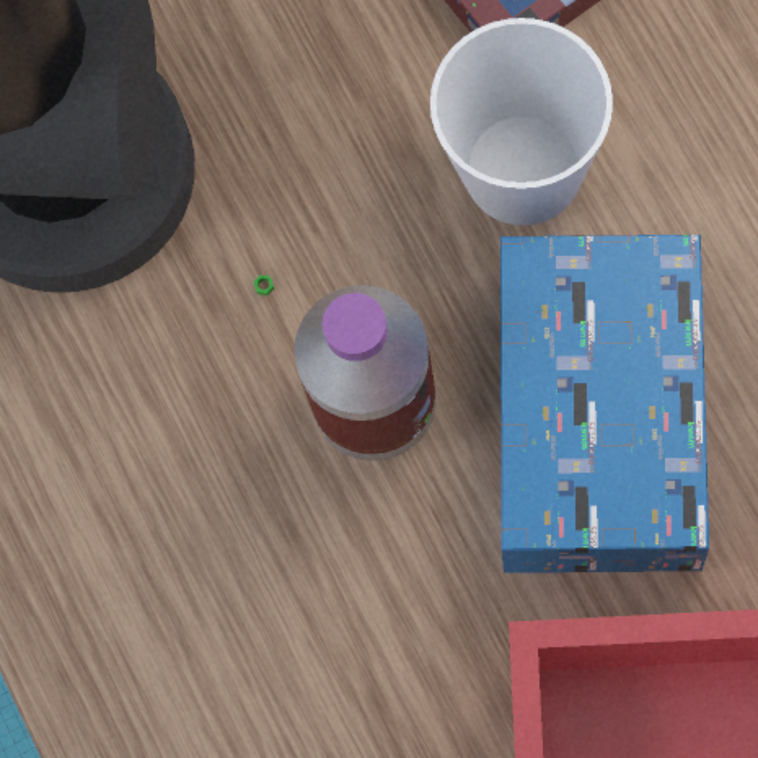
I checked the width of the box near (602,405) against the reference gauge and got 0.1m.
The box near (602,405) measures 0.1m across.
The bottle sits 1.137m from the camera.
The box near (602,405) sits 1.191m from the camera.
